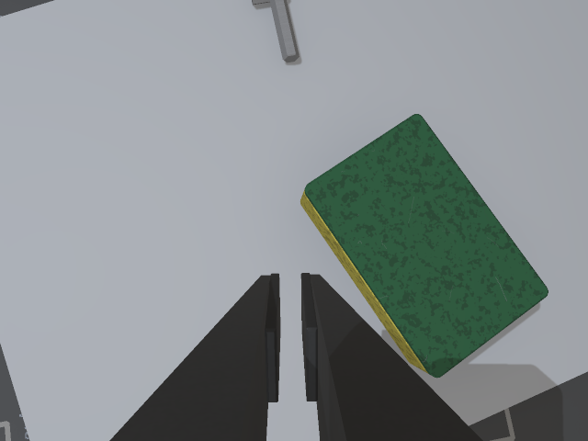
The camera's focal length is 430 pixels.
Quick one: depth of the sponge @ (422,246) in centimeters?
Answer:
around 19.4 centimeters
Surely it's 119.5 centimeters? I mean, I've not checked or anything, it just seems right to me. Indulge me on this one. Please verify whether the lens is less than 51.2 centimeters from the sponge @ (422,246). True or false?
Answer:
true
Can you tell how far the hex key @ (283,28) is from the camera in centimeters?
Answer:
around 23.4 centimeters
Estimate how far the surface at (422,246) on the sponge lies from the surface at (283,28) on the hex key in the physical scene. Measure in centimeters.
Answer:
around 13.7 centimeters
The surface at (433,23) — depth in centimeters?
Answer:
around 24.8 centimeters
